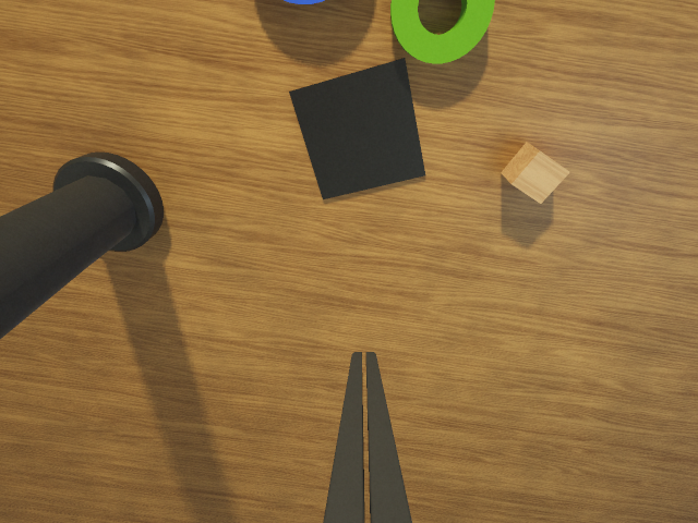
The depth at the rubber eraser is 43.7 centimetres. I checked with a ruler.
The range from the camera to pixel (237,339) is 43.8 centimetres.
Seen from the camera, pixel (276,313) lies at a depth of 41.6 centimetres.
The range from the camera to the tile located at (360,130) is 31.5 centimetres.
